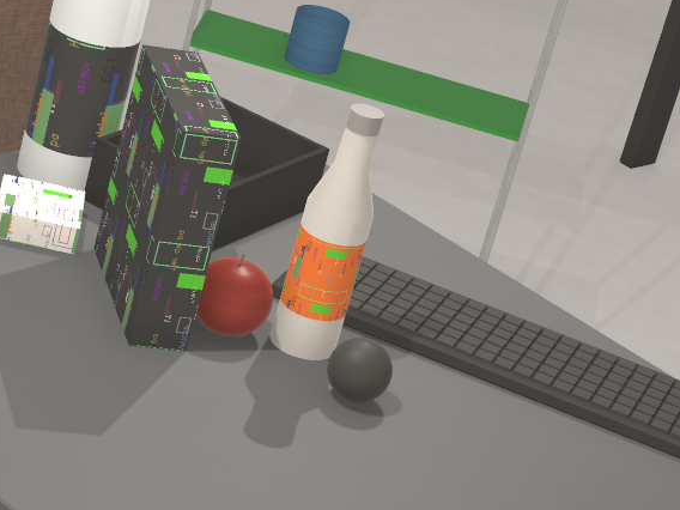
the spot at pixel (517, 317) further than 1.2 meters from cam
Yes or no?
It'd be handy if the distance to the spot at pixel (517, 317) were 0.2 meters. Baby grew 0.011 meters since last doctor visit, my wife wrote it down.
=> yes
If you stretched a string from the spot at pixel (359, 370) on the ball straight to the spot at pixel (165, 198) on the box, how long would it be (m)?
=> roughly 0.2 meters
